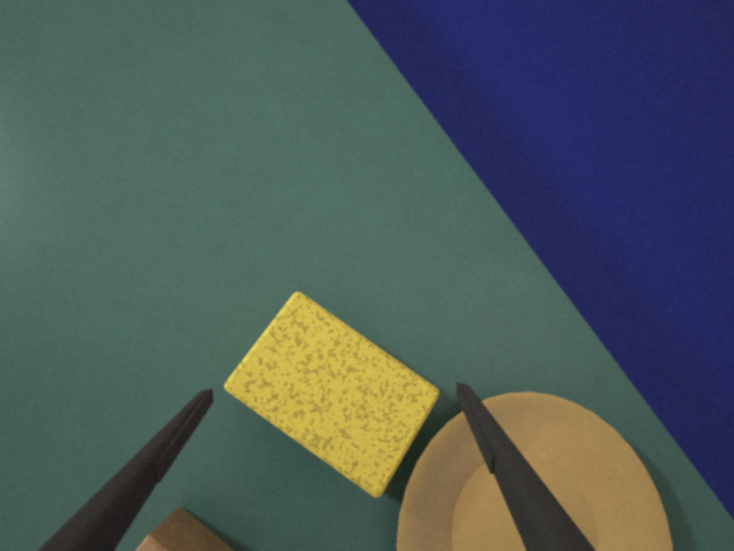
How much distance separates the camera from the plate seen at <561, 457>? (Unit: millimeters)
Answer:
241
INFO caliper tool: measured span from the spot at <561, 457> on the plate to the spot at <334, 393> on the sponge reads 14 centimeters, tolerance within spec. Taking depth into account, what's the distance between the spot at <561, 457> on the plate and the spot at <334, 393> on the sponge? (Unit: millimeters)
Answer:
140
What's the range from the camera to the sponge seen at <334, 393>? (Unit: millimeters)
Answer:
203
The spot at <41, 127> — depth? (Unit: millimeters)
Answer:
253
